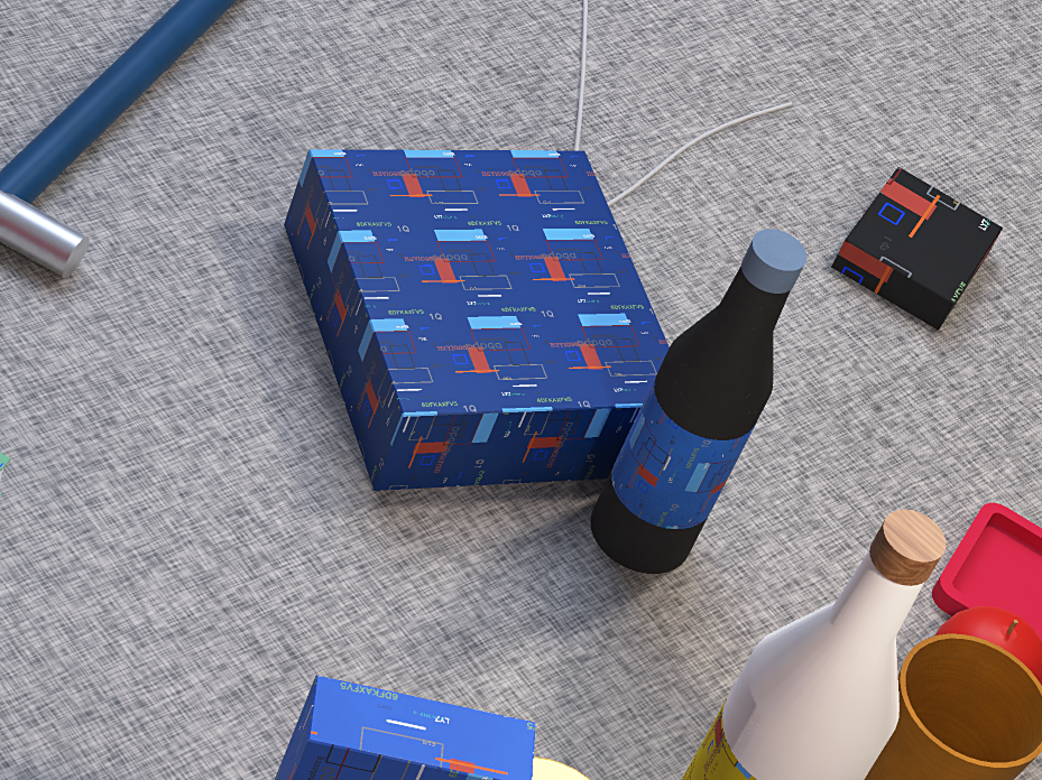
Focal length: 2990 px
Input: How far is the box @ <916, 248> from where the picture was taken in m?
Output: Its depth is about 1.91 meters.
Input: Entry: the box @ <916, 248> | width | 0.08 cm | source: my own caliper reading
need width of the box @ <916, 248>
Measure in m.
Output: I think there's been a mix-up: it looks like 0.08 meters, not 0.08 cm.
